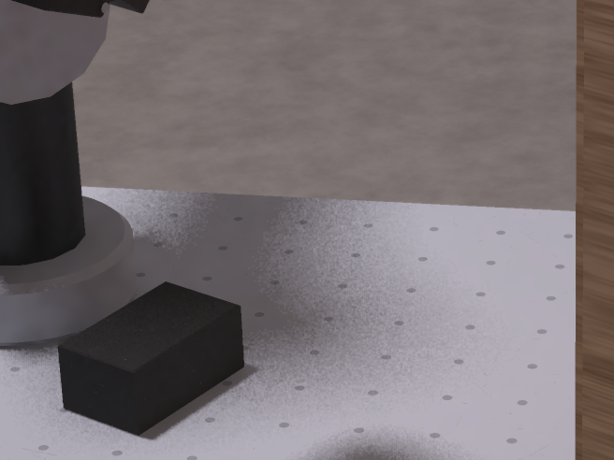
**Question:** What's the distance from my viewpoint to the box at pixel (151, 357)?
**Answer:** 130.4 centimetres

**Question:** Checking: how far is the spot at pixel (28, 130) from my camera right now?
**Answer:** 136.9 centimetres

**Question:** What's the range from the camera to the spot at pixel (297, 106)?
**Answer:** 353.4 centimetres

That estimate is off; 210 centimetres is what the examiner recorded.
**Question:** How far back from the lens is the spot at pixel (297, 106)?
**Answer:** 210 centimetres

